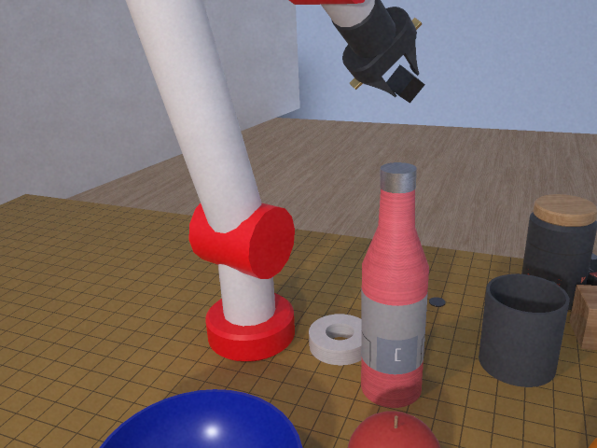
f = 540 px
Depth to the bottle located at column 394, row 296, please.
47.2 centimeters.

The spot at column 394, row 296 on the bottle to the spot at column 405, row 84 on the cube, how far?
43.8 centimeters.

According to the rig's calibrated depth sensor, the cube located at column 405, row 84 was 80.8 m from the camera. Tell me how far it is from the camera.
I think there's been a mix-up: it looks like 80.8 centimeters, not 80.8 m.

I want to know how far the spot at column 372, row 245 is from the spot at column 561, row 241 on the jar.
26.8 centimeters.

